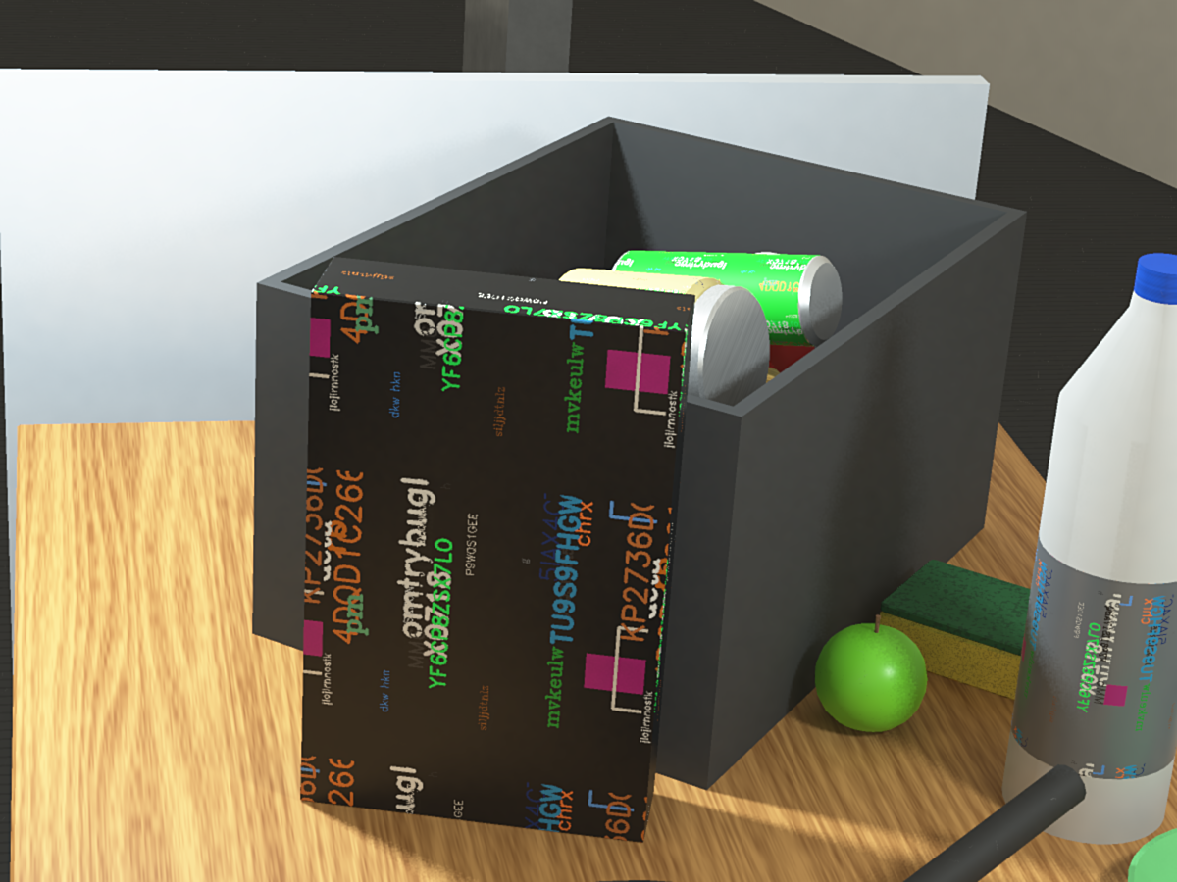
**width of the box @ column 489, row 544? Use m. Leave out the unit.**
0.18

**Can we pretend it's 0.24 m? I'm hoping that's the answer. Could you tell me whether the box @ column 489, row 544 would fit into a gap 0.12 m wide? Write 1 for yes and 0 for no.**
0

